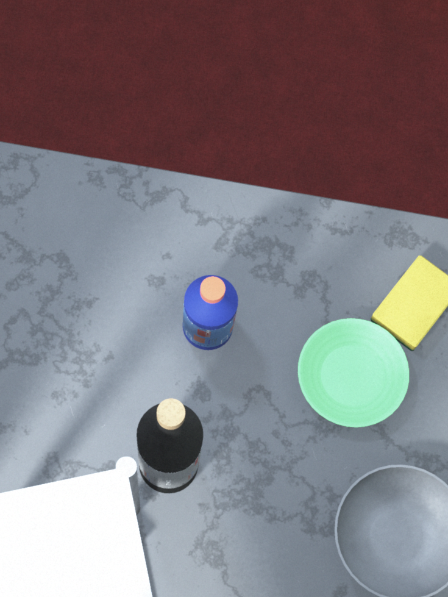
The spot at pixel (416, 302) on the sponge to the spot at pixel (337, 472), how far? They're about 0.8 ft apart.
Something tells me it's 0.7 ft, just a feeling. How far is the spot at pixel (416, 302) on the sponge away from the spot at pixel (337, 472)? I'd say 0.8 ft.
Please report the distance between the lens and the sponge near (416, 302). It's roughly 5.5 ft from the lens.
